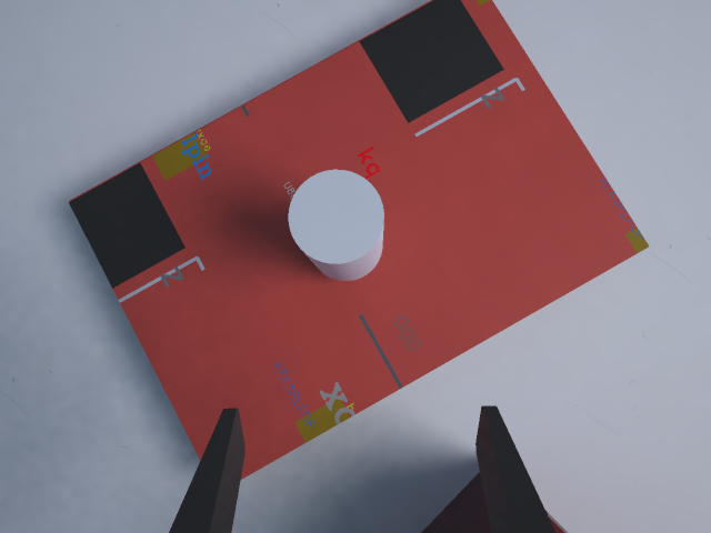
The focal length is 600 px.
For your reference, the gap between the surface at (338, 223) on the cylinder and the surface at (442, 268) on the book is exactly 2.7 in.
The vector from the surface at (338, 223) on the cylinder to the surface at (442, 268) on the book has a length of 2.7 in.
